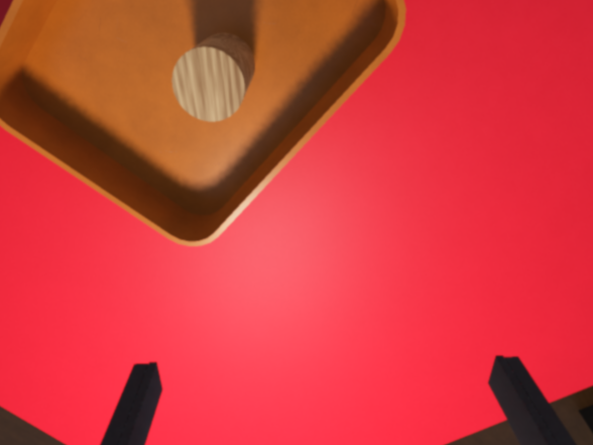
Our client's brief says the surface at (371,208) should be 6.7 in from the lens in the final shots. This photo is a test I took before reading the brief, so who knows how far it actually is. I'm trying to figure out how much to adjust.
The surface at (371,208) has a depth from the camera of 15.3 in.
